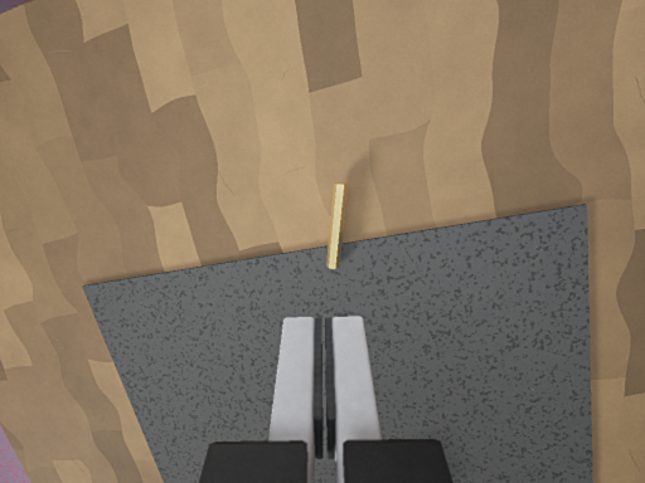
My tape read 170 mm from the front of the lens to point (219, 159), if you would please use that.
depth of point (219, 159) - 170 mm.
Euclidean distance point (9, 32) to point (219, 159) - 130 mm.
